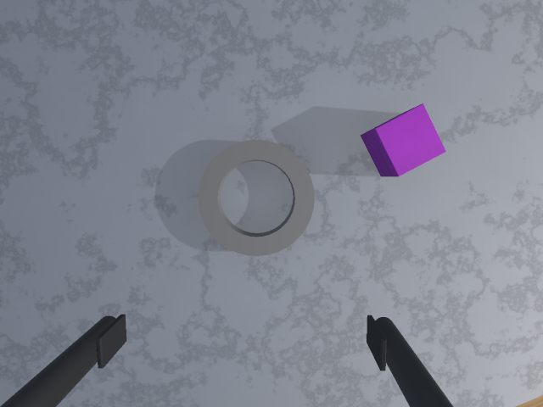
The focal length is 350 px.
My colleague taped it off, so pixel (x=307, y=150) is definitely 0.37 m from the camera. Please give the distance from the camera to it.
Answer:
0.37 m.
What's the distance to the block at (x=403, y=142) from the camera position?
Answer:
0.322 m.
